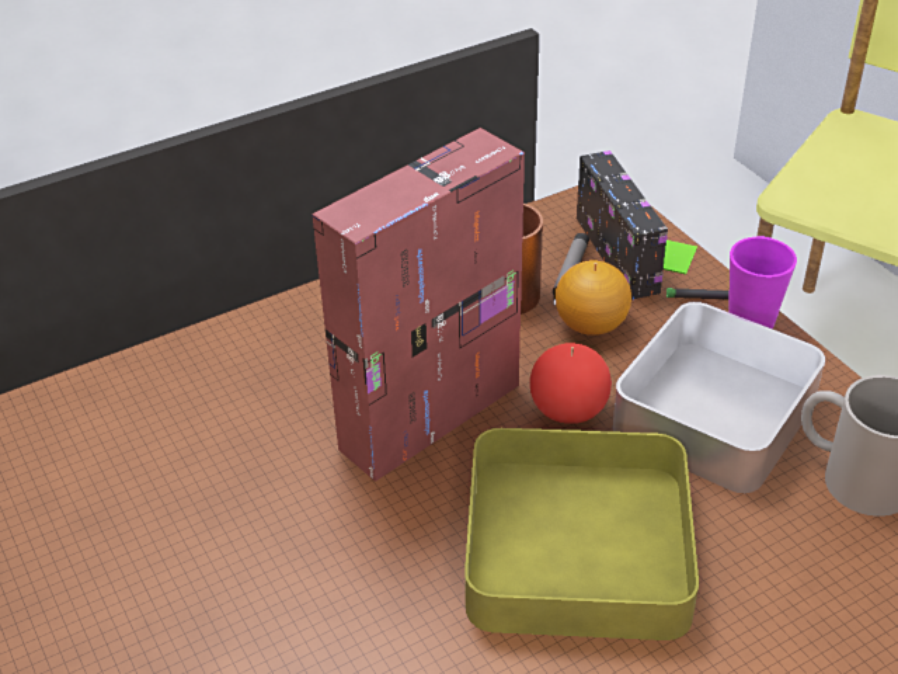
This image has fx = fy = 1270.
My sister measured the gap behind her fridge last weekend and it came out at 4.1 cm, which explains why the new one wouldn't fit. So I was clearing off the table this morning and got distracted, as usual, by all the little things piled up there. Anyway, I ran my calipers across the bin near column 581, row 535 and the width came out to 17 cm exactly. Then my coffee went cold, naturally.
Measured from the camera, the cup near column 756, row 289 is 109 cm away.
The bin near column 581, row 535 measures 17 cm across.
